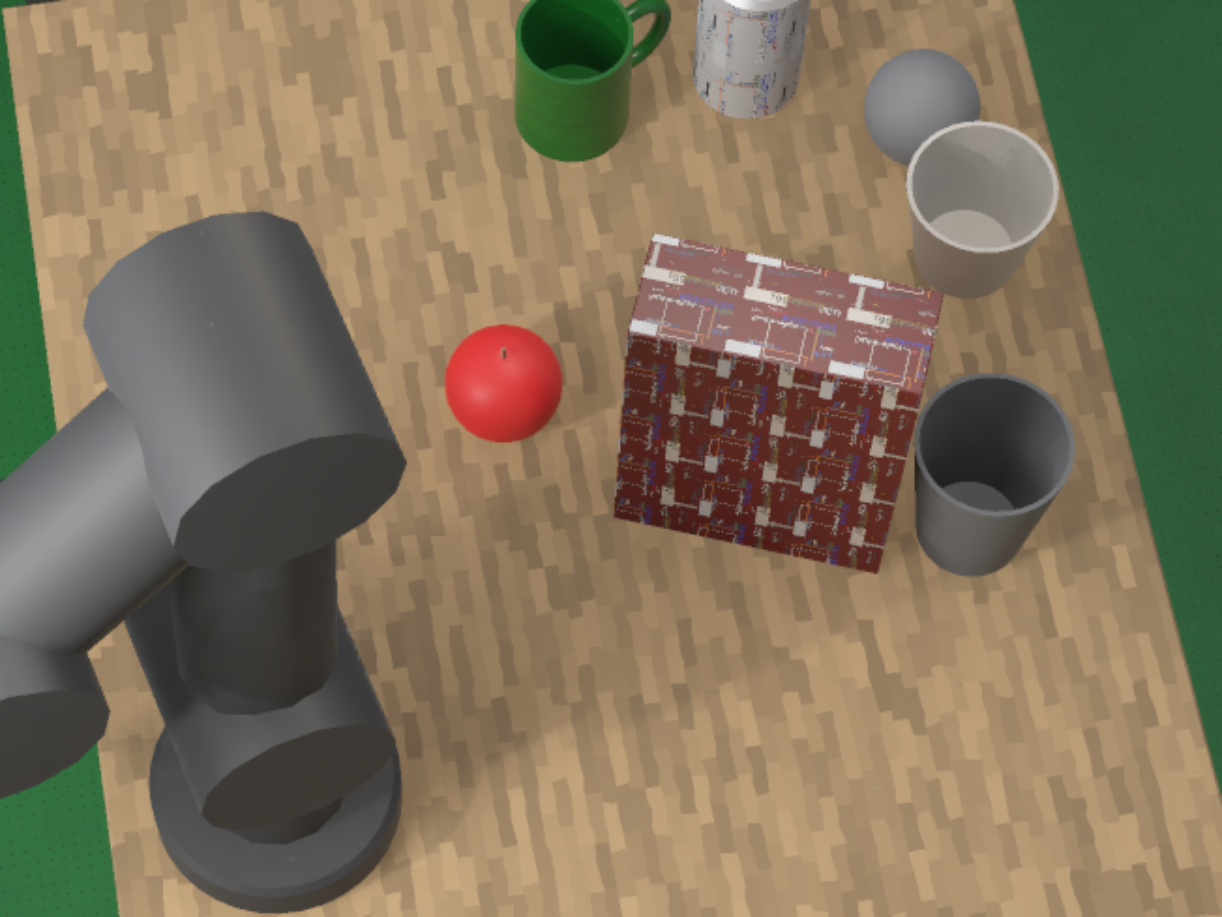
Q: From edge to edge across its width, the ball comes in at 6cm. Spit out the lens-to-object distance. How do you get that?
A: Real span = 6.0 cm (your figure)
Endpoints: (869, 130), (966, 70)
Apparent span = sqrt((966 - 869)^2 + (130 - 70)^2) = 114 px
Focal length ≈ 3360 px
Distance from the camera = focal length * real span / apparent span = 3360 * 6.0 / 114 = 176.8 cm
